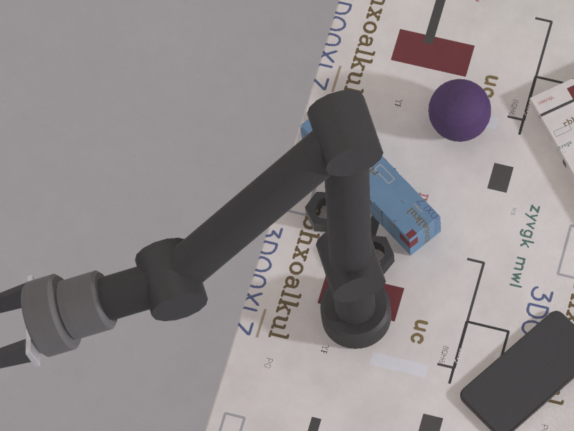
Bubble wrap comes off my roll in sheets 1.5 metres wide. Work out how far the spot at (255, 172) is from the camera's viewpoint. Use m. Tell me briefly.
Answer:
Somewhere near 4.34 metres.
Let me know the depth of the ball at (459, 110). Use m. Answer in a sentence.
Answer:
Its depth is about 3.57 metres.
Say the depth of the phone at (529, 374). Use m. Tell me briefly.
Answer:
Somewhere near 3.5 metres.
